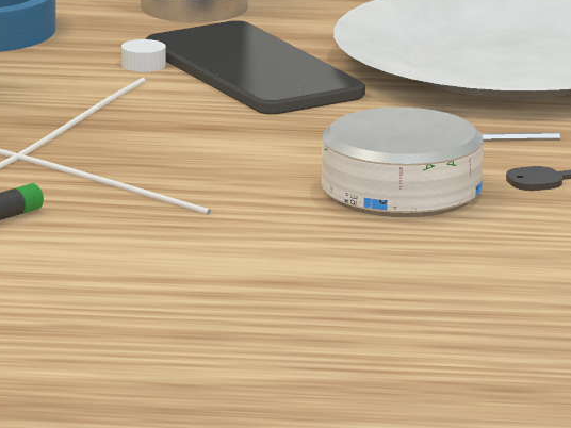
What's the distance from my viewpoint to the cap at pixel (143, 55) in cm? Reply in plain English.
The camera is 257 cm from the cap at pixel (143, 55).
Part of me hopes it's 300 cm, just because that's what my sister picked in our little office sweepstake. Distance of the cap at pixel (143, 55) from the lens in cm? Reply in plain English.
Somewhere near 257 cm.
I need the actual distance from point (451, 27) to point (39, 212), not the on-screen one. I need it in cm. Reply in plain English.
39 cm or so.
